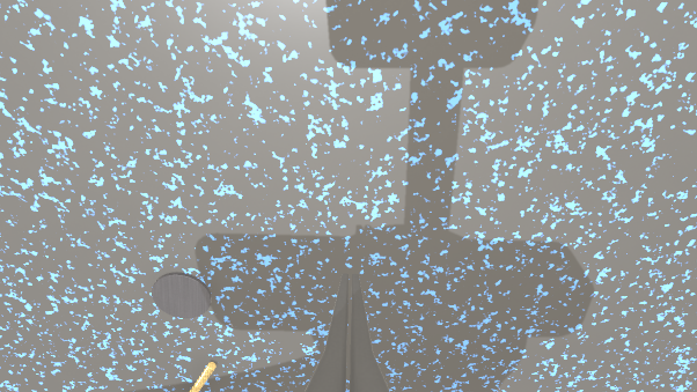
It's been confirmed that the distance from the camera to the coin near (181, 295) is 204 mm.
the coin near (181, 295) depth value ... 204 mm
